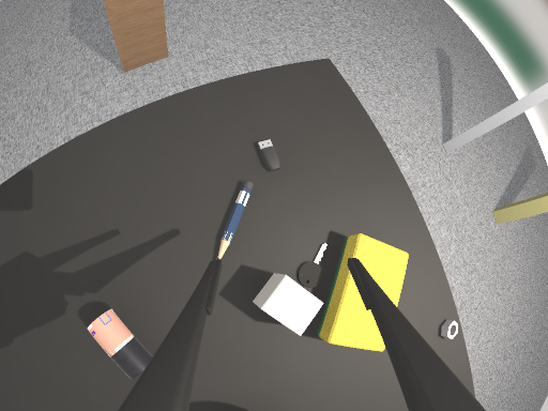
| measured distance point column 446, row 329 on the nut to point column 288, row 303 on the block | 10.4 in |
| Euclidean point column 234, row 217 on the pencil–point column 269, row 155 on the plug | 3 in |
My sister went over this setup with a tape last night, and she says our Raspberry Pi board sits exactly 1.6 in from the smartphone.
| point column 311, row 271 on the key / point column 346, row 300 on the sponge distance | 1.8 in |
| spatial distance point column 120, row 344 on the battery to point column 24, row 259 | 6.1 in |
